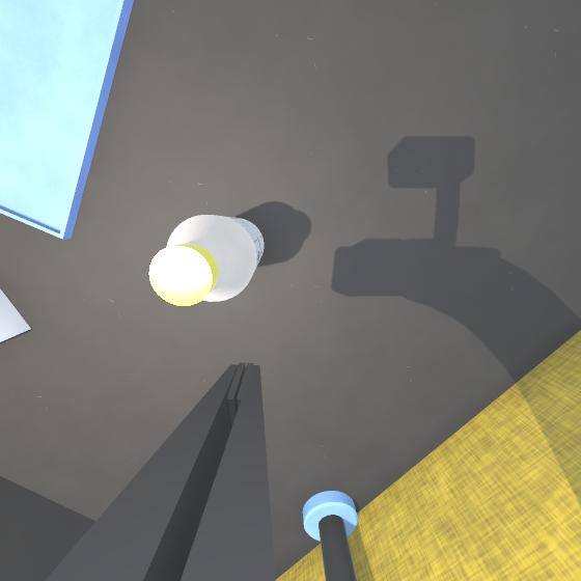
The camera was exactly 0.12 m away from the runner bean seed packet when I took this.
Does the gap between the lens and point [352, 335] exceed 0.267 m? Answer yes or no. Yes.
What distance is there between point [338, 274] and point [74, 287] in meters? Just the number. 0.325
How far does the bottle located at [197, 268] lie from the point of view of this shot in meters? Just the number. 0.119
